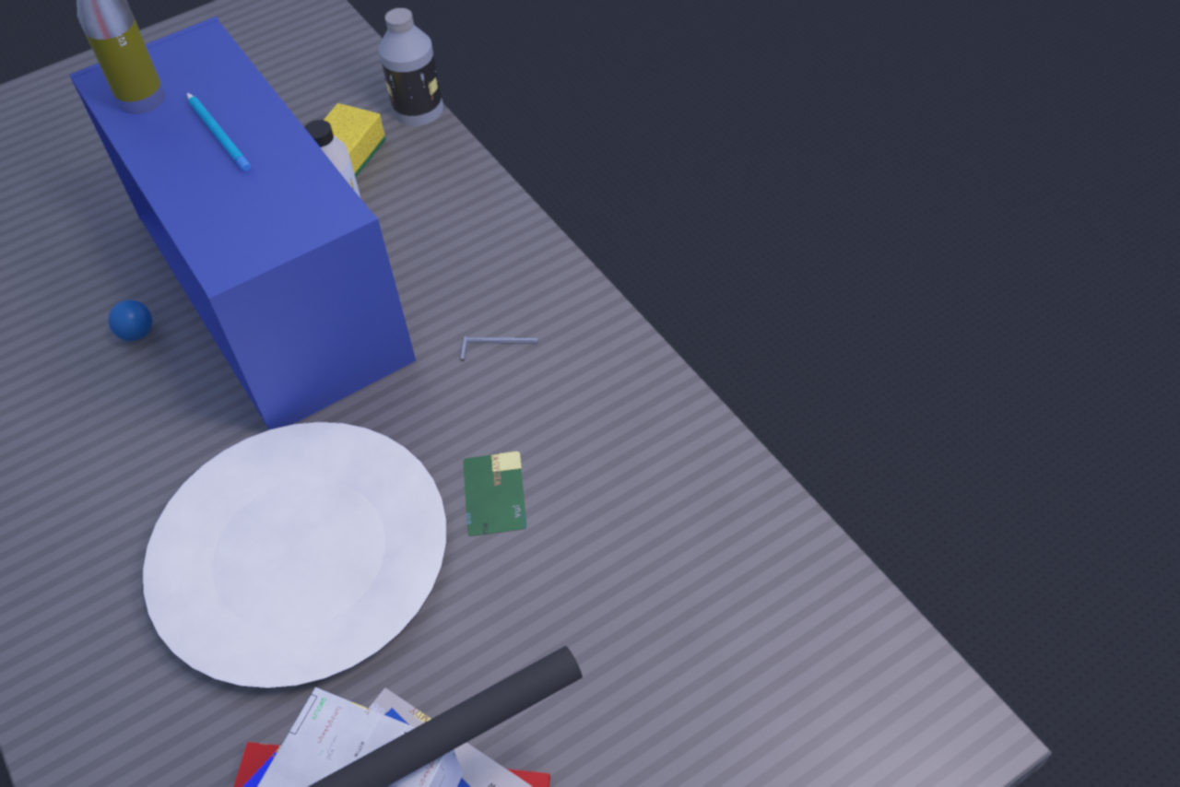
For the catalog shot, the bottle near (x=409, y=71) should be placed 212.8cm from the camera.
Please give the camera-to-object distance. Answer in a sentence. Measured from the camera, the bottle near (x=409, y=71) is 136.1cm away.
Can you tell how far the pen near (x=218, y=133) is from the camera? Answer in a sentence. The camera depth at the pen near (x=218, y=133) is 111.3cm.
